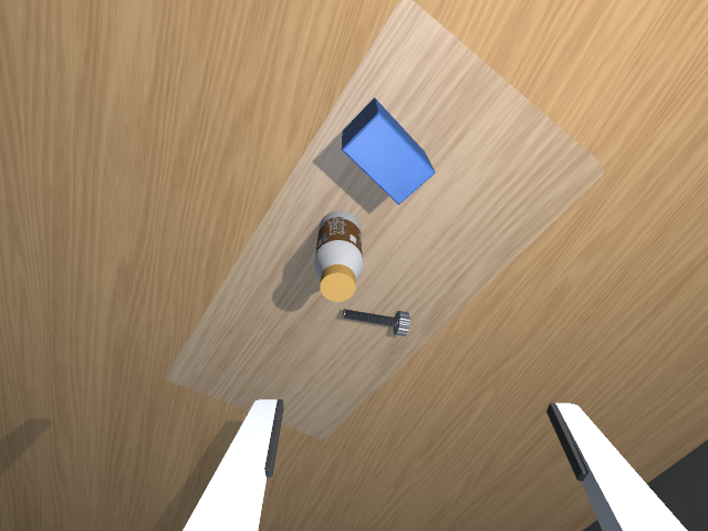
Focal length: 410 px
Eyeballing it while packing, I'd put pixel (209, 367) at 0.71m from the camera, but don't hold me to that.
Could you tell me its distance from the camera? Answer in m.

0.541m

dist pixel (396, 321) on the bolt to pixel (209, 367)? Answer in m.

0.258m

